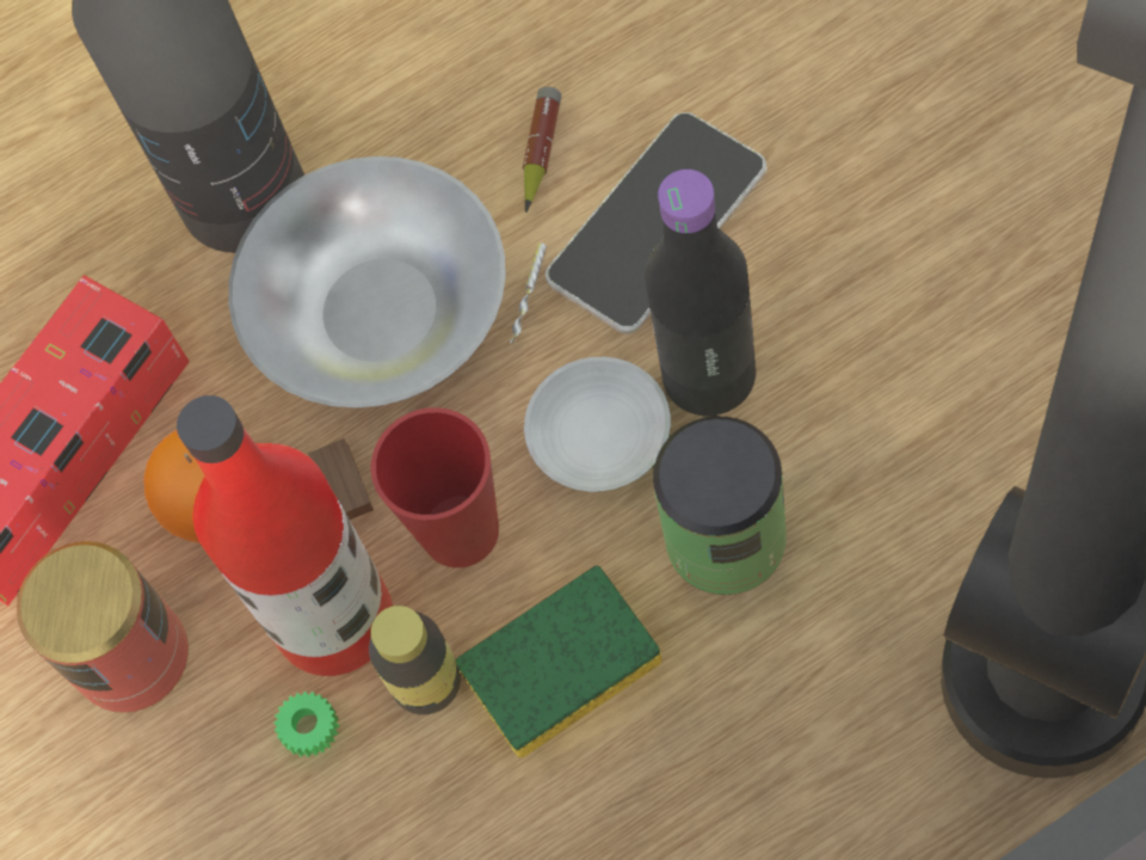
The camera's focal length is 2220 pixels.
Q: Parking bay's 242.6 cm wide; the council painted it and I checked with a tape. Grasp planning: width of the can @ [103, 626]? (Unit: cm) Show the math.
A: Distance ≈ 128.0 cm
Edge pixels: (58, 672), (147, 583)
Size in the image = √((147 - 58)² + (672 - 583)²) = 126 px
Physical size = distance × size in the image / focal length = 128.0 × 126 / 2220 = 7.3 cm
